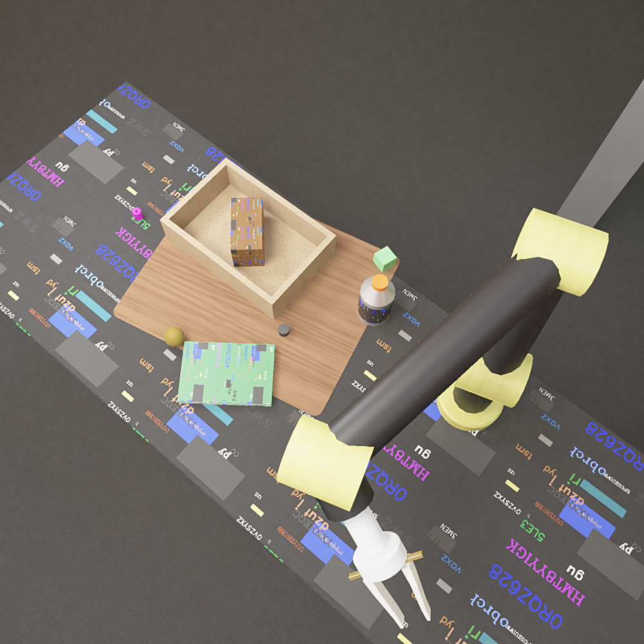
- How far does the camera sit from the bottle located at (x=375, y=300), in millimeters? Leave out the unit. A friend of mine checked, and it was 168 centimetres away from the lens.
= 1680
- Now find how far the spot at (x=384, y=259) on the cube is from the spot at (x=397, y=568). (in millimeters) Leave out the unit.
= 901
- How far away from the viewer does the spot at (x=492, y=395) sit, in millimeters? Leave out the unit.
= 1468
